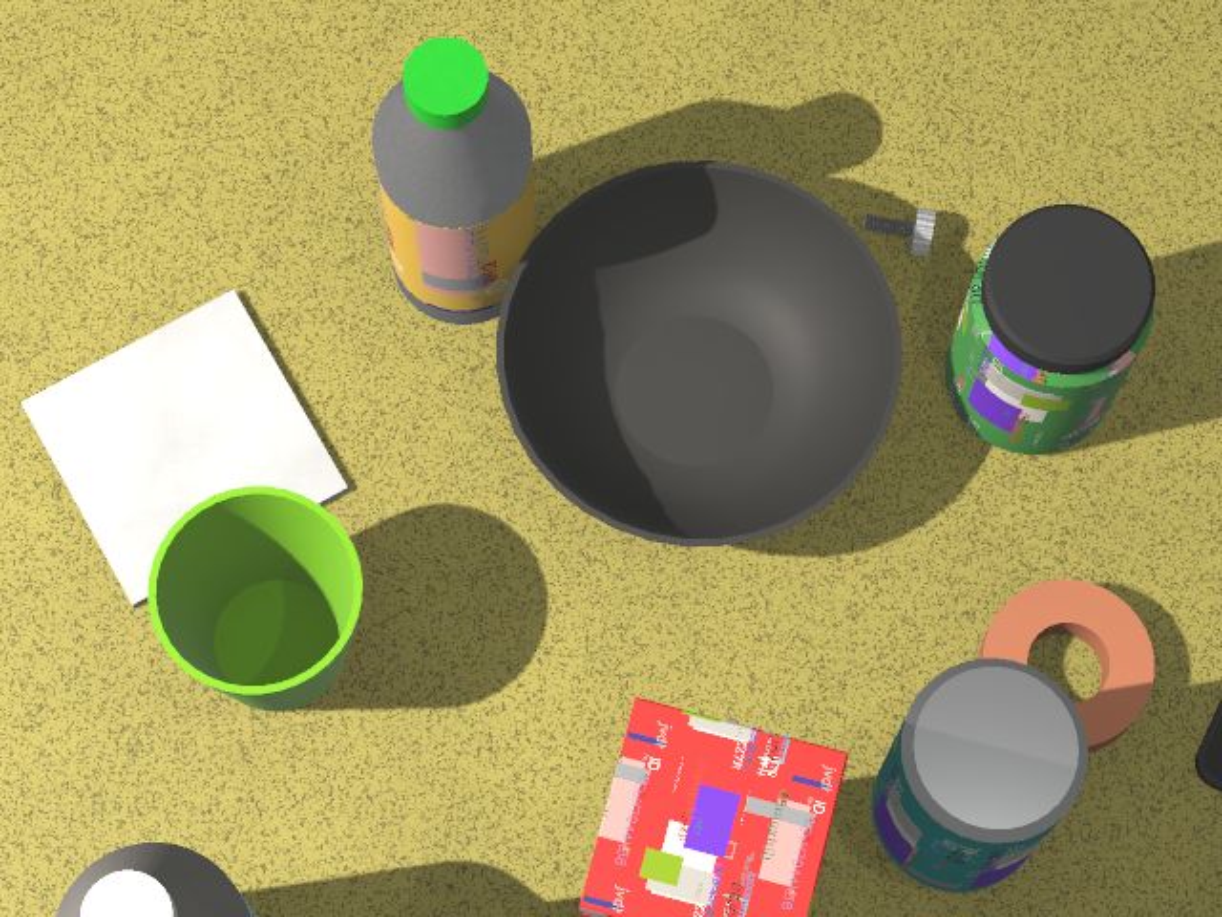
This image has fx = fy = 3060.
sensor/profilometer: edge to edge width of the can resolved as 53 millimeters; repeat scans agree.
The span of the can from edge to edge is 53 millimeters.
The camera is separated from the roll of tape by 1006 millimeters.
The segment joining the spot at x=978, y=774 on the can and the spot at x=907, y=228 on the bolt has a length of 227 millimeters.
